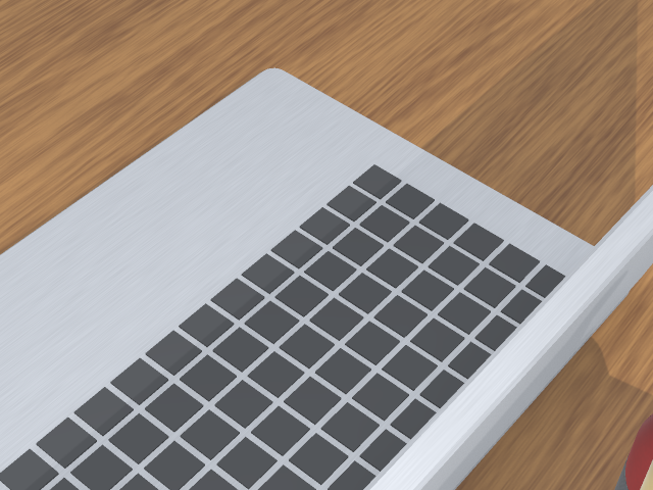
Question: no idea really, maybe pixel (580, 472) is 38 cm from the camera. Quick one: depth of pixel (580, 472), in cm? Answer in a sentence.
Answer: I'd estimate 46.9 cm.

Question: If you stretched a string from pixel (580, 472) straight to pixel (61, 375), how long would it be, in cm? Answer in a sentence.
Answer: The distance is about 20.6 cm.

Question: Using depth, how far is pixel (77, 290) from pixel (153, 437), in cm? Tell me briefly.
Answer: Looks like 8.3 cm.

